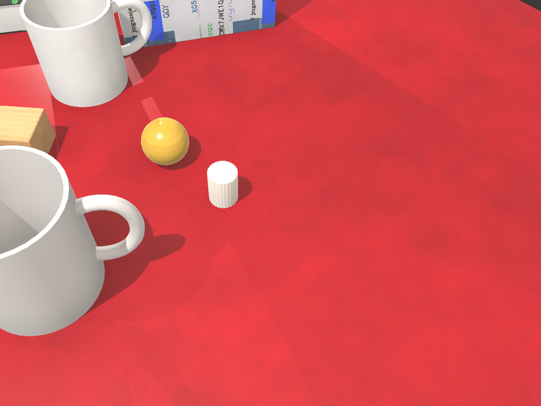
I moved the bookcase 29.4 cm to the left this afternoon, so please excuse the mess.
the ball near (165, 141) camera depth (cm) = 41.3
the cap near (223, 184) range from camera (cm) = 39.3
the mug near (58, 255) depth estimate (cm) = 30.1
